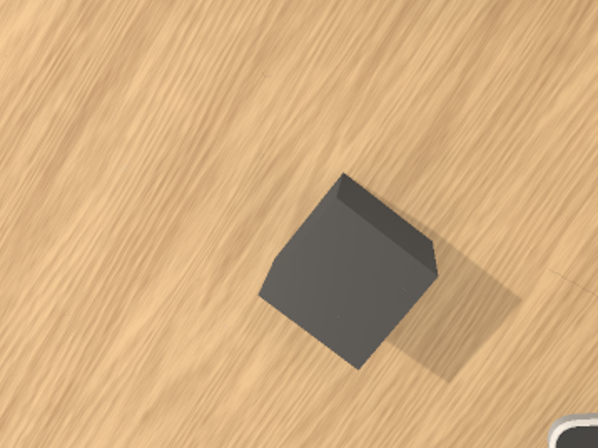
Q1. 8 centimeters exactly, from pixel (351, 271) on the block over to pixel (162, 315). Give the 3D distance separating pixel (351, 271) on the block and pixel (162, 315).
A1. Based on your figure, 8 centimeters.

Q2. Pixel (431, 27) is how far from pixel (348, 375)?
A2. It comes to 11.9 centimeters.

